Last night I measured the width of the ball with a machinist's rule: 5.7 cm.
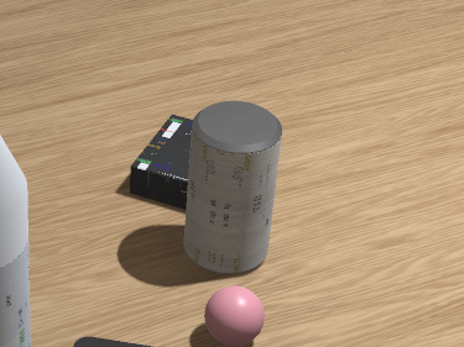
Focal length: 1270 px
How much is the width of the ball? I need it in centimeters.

5.7 cm

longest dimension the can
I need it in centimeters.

18.4 cm

